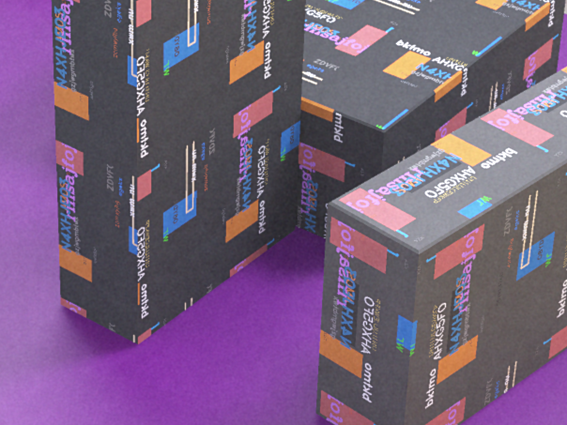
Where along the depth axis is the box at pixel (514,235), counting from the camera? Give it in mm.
I'd say 717 mm.
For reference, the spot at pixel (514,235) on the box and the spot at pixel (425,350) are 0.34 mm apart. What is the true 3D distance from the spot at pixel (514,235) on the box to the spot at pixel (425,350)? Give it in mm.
That 0.34 mm doesn't fit this picture. I'd estimate 50 mm.
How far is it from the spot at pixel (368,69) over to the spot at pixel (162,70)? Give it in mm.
Somewhere around 129 mm.
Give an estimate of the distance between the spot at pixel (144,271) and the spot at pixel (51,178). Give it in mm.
119 mm
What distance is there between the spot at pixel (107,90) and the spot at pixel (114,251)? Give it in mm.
I get 67 mm.
